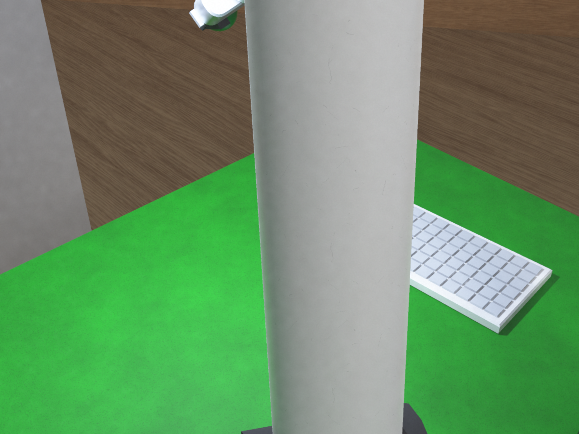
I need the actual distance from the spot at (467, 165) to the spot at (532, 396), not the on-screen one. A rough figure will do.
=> 44 cm
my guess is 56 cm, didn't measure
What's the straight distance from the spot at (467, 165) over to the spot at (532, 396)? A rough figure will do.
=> 44 cm
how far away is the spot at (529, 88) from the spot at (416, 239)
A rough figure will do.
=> 271 cm
